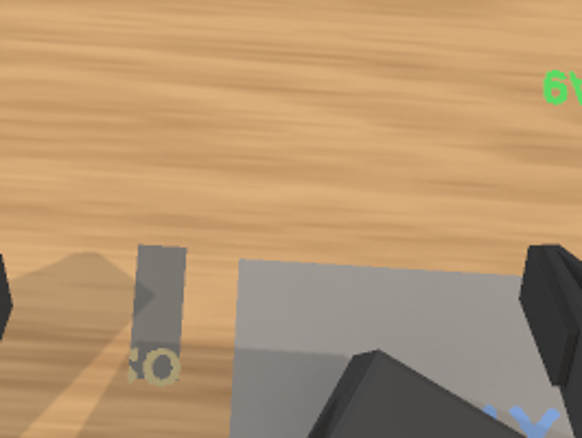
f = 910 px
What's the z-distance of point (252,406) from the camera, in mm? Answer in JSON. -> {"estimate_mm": 193}
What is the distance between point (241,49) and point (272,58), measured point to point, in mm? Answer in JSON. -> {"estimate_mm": 7}
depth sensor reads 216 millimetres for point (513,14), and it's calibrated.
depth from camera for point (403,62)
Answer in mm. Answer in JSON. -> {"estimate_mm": 211}
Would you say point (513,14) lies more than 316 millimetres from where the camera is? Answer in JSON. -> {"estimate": false}
